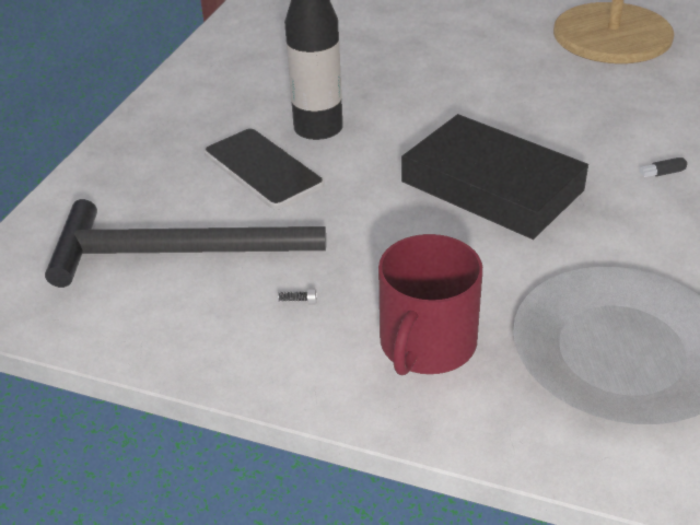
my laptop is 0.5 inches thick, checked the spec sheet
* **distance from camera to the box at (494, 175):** 38.6 inches
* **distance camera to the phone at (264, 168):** 41.5 inches
